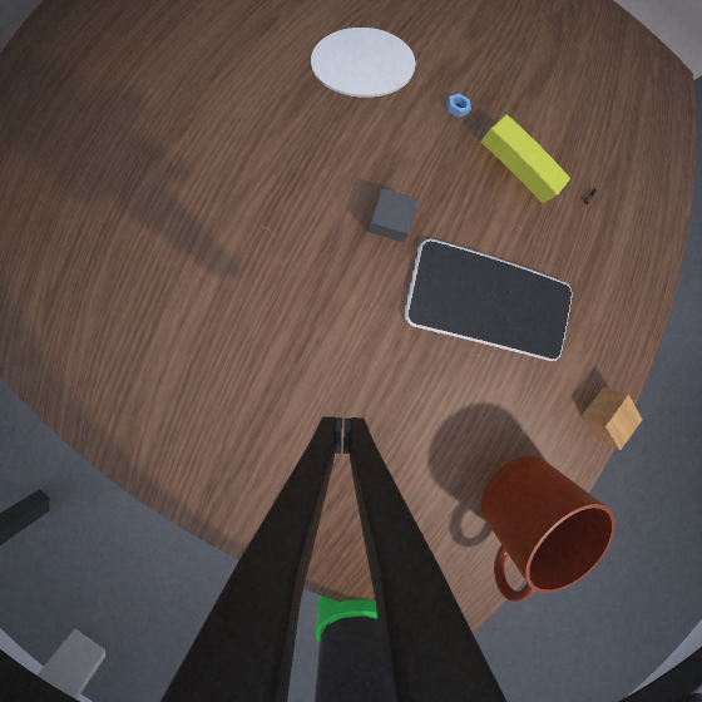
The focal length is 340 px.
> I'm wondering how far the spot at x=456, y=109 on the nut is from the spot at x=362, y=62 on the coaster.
About 99 millimetres.
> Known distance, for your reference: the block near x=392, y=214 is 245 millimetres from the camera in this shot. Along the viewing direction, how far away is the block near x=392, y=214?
245 millimetres.
